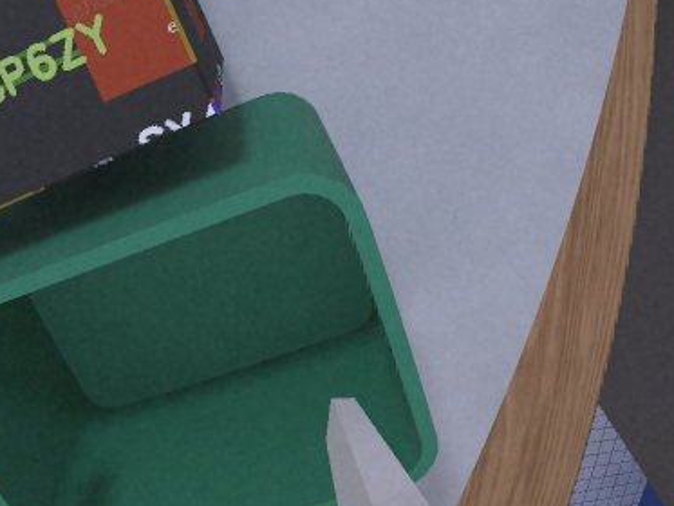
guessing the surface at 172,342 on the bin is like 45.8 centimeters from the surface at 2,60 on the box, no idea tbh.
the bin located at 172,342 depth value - 22.6 centimeters
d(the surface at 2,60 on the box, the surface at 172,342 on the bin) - 12.4 centimeters
